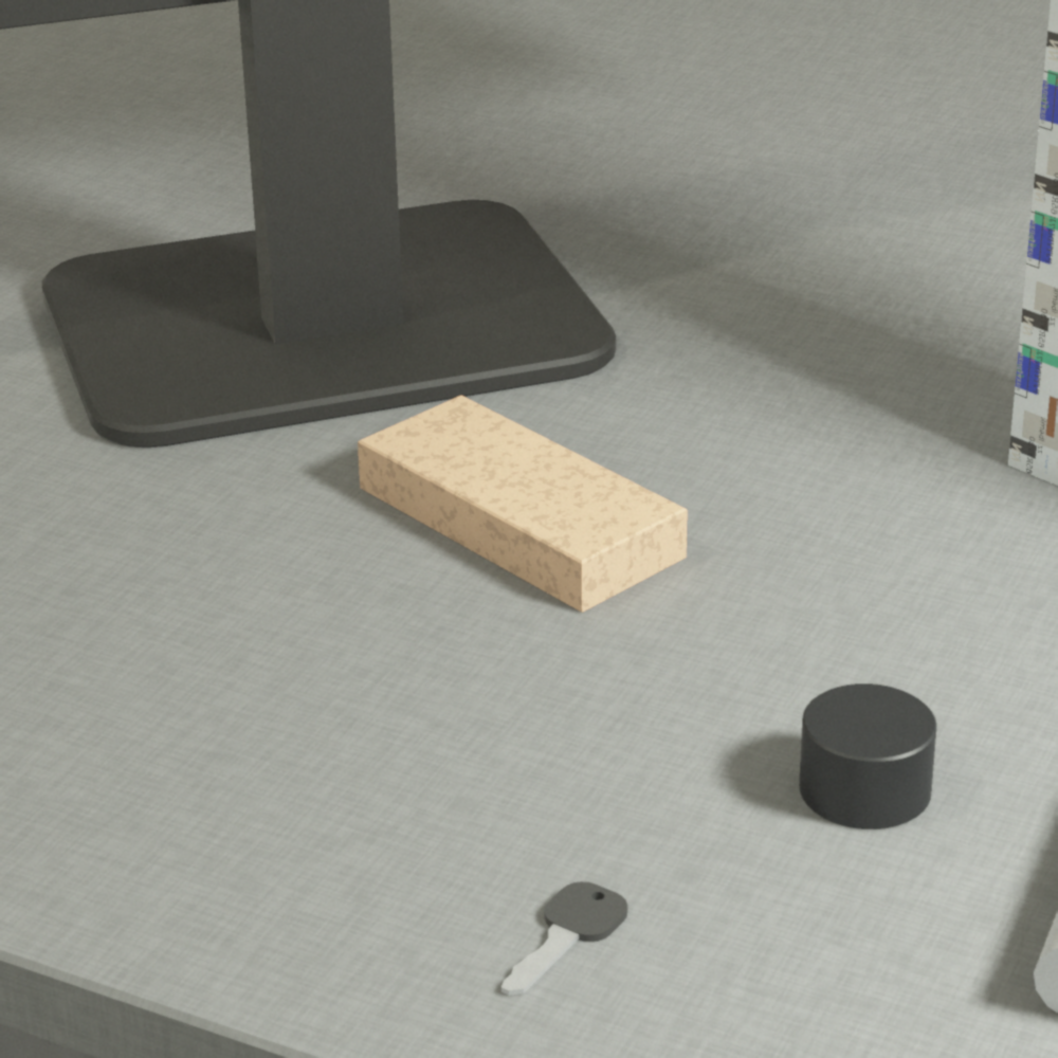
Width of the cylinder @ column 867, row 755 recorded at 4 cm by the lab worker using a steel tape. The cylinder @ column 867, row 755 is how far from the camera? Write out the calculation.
Physical size ≈ 4.0 cm (from the question)
Opposite edges: (801, 752), (933, 760)
Size in the image = √((933 − 801)² + (760 − 752)²) = 132 px
Focal length ≈ 2620 px
Distance = focal length × physical size ÷ size in the image = 2620 × 4.0 ÷ 132 = 79.4 cm
